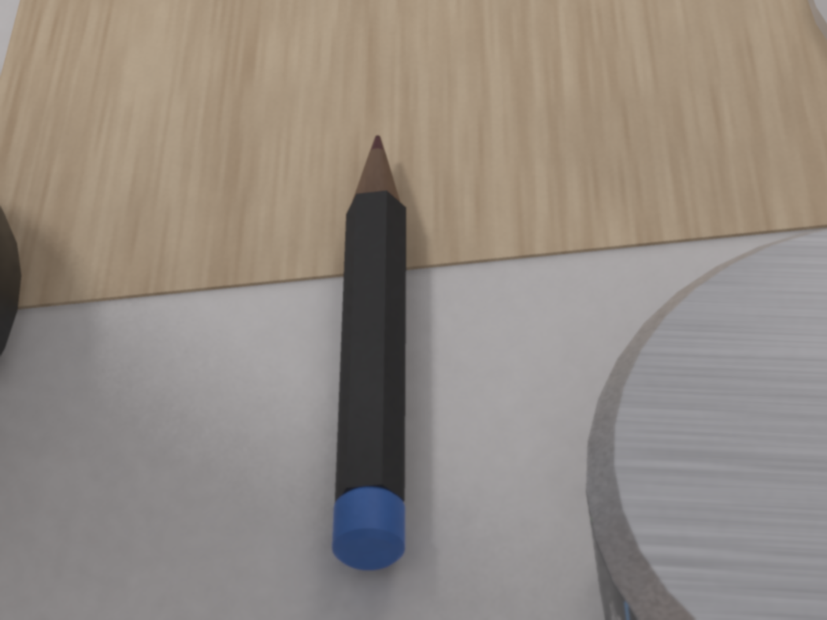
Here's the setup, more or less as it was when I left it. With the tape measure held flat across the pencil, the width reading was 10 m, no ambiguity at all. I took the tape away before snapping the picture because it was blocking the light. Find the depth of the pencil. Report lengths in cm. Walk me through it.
10 m can't be right, so I'll go by the picture.
True size ~ 1.0 cm
Endpoints: (340, 351), (405, 353)
Apparent size = sqrt((405 - 340)**2 + (353 - 351)**2) = 65 px
Focal length ~ 1660 px
Depth = focal length * true size / apparent size = 1660 * 1.0 / 65 = 25.5 cm
